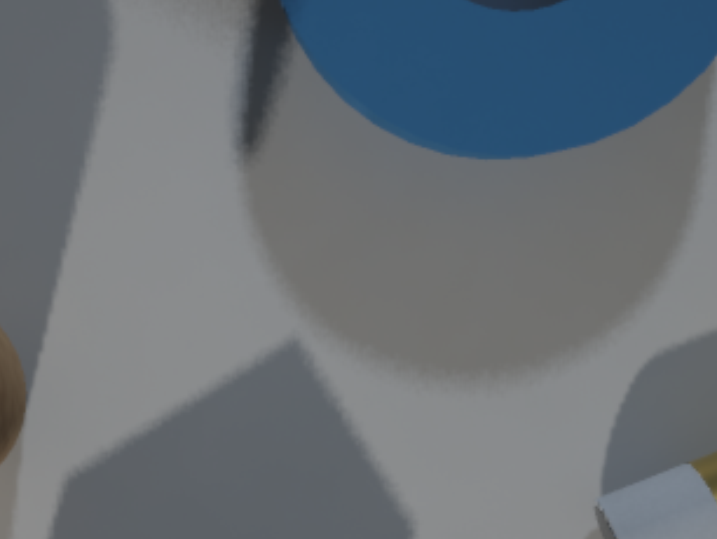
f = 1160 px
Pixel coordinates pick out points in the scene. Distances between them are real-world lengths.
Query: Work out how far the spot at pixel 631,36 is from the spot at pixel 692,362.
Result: 55 millimetres
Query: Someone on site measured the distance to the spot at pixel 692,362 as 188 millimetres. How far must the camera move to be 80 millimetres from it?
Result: 108 millimetres
